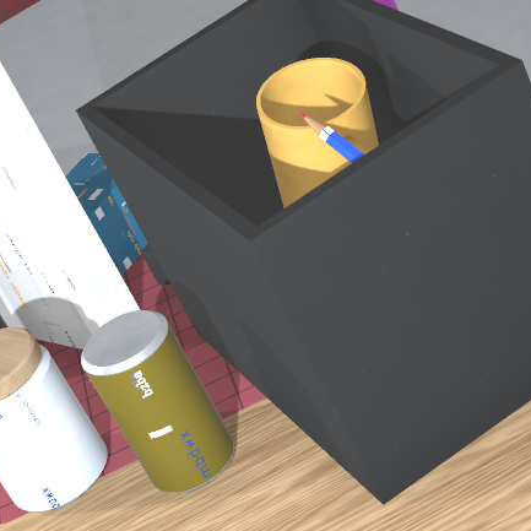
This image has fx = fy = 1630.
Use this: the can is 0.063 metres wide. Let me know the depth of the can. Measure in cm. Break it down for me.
Real size = 6.3 cm (from the question)
Opposite edges: (118, 426), (198, 378)
Apparent size = sqrt((198 - 118)**2 + (426 - 378)**2) = 93 px
Distance from the camera = focal length * real size / apparent size = 1630 * 6.3 / 93 = 110.4 cm
